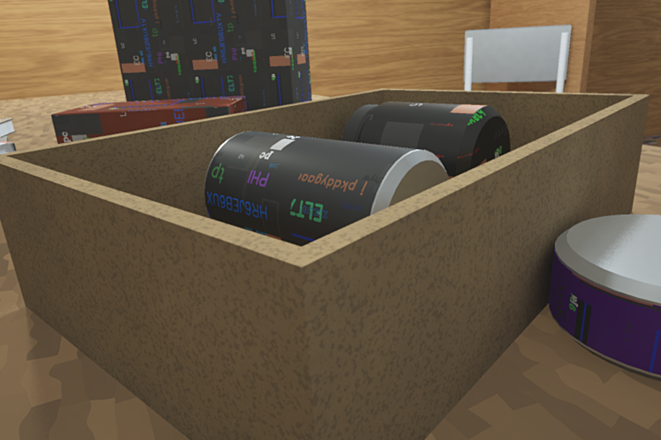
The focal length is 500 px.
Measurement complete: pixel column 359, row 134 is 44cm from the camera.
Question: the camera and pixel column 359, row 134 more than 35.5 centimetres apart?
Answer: Yes.

